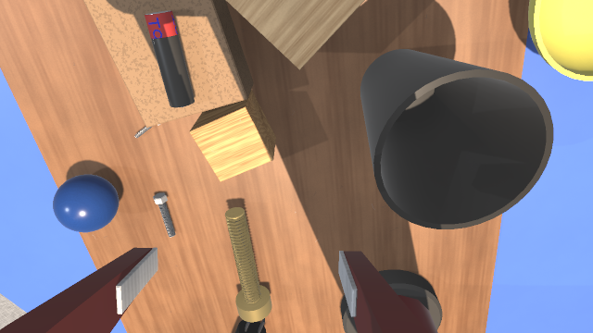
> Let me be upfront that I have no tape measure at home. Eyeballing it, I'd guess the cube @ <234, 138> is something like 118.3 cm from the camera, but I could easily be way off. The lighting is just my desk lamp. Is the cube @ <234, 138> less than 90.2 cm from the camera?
yes
